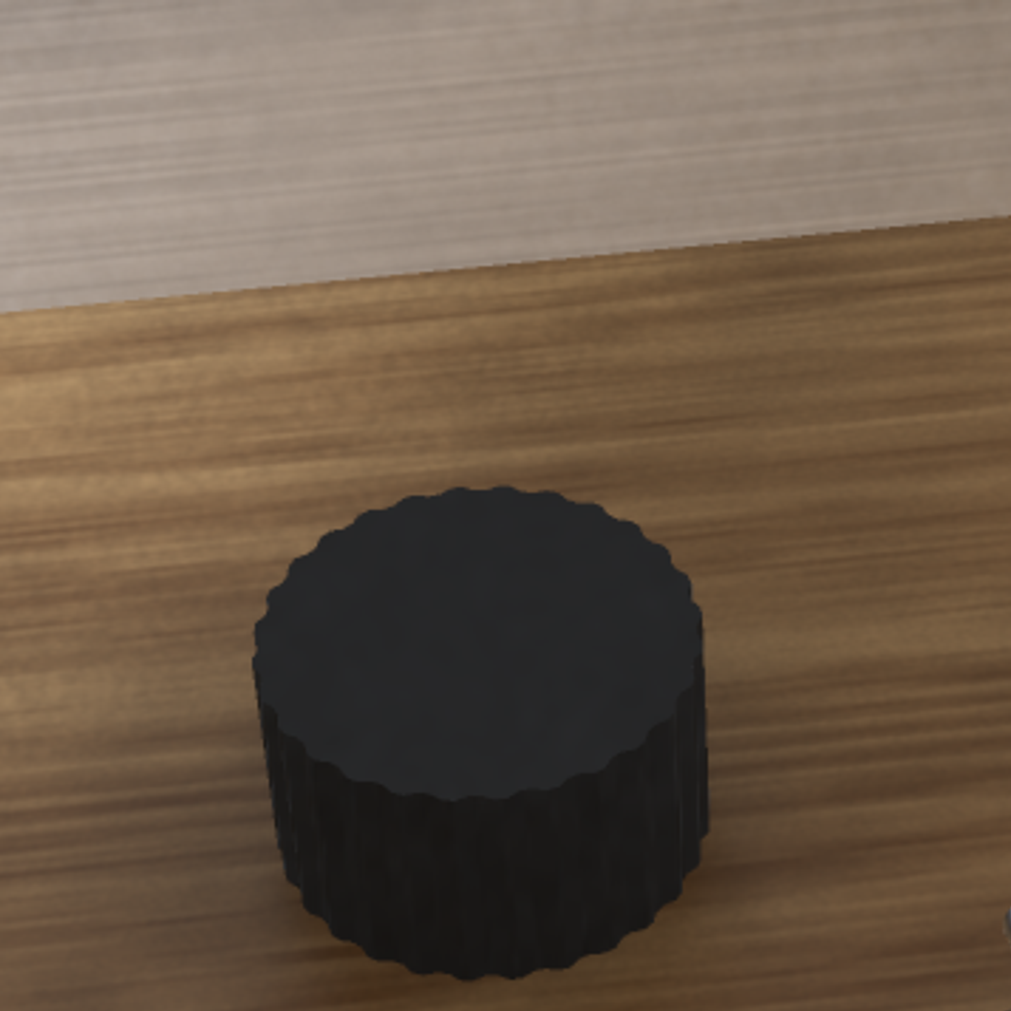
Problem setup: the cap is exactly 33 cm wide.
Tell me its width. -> It looks closer to 33 millimeters, so I'd double-check that 33 cm.
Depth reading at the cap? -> ~311 millimeters
